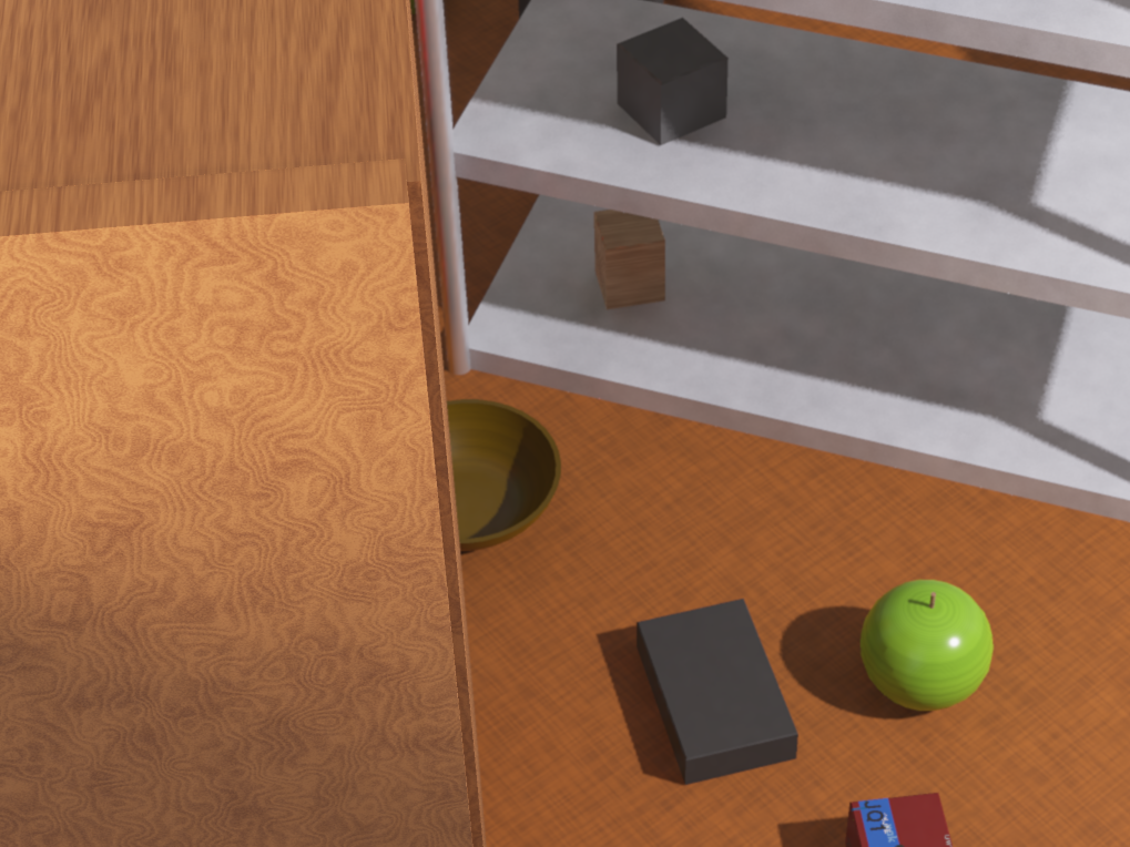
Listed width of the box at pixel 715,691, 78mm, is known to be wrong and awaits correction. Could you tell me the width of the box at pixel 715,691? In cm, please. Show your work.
Distance ≈ 115.8 cm
Endpoints: (659, 710), (772, 671)
Apparent size = √((772 - 659)² + (710 - 671)²) = 120 px
Focal length ≈ 2260 px
Actual size = distance × apparent size / focal length = 115.8 × 120 / 2260 = 6.1 cm
